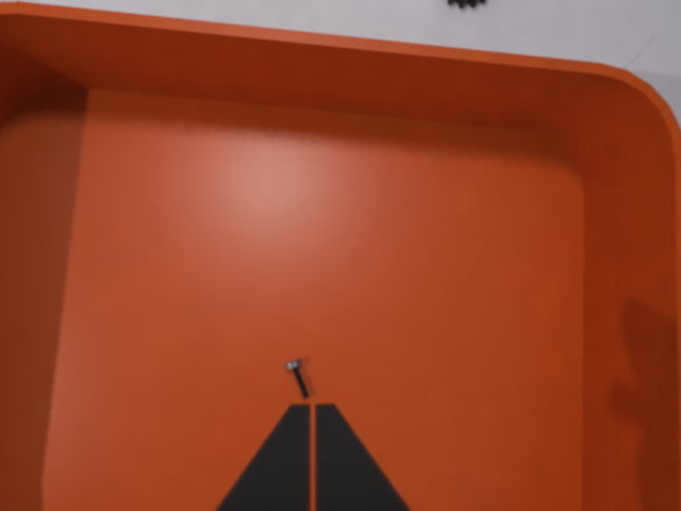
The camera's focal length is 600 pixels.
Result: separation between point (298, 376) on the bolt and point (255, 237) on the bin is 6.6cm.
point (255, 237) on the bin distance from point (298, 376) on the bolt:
6.6cm
